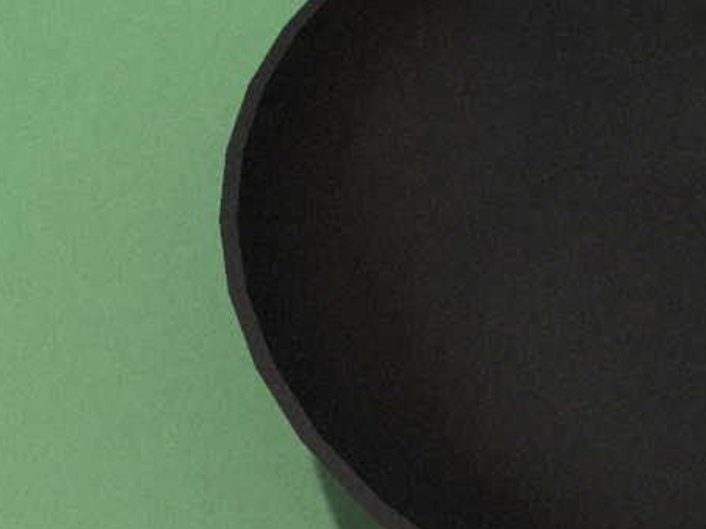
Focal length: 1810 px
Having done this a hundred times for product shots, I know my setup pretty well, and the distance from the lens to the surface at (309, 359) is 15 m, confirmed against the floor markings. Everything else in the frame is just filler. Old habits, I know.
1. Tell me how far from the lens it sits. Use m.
That 15 m doesn't fit this picture. I'd estimate 0.314 m.
